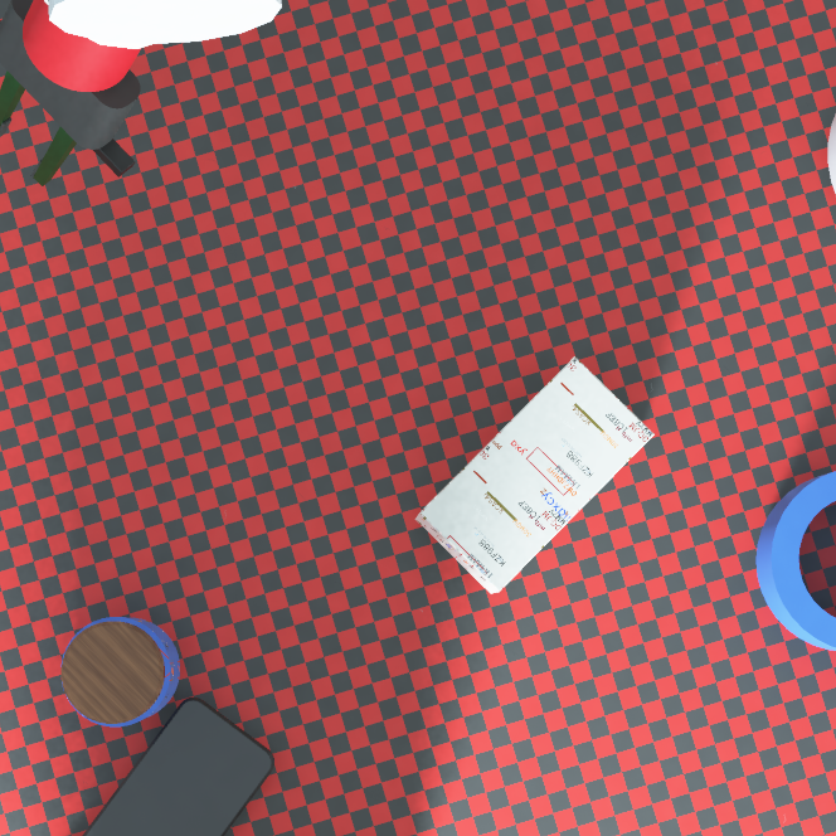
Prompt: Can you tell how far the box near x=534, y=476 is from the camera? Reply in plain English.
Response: Close to 4.2 ft.

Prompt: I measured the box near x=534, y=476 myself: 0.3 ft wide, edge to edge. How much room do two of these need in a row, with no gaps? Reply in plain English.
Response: It works out to 0.6 ft.

